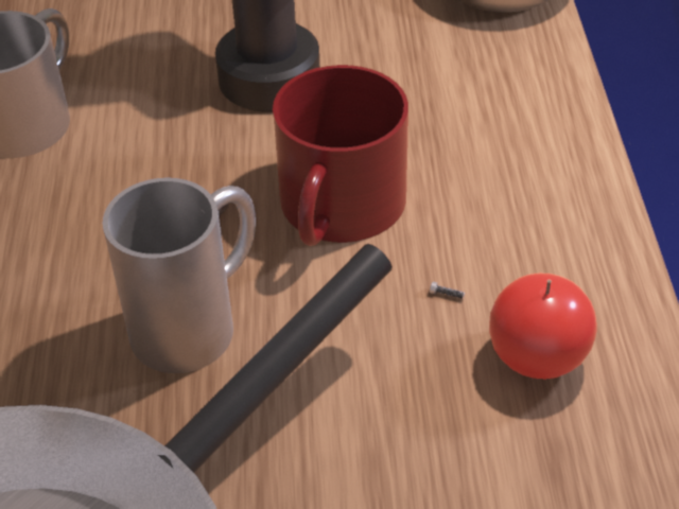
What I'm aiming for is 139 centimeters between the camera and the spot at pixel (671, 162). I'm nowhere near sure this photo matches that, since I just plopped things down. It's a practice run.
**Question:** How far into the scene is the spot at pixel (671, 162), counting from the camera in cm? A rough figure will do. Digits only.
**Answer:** 174

